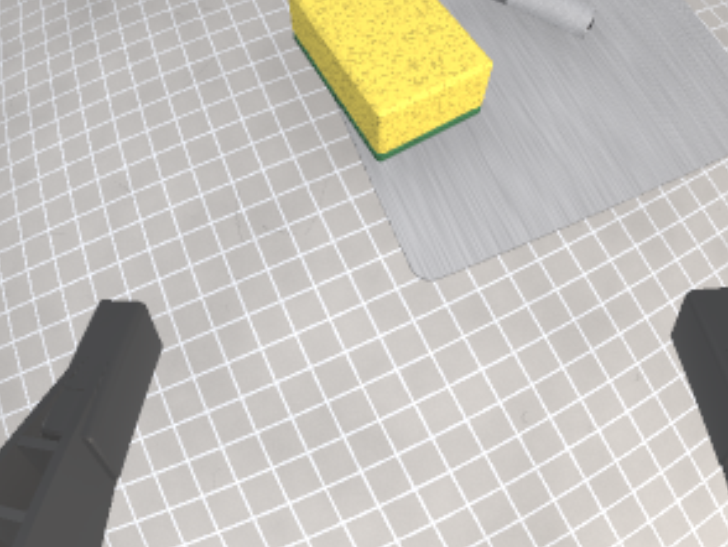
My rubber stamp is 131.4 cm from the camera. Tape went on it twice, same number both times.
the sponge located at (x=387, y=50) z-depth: 24.1 cm
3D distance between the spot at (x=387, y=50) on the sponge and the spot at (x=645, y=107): 13.9 cm
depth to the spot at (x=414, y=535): 21.6 cm
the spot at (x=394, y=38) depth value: 24.4 cm
